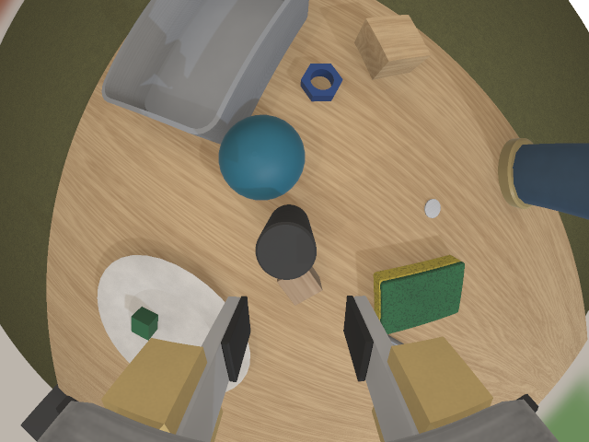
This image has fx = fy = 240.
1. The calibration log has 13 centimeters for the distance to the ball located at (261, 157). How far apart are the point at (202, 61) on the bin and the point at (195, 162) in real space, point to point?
9 centimeters.
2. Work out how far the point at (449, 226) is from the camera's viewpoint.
20 centimeters.
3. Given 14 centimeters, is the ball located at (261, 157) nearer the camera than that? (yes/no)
Yes.
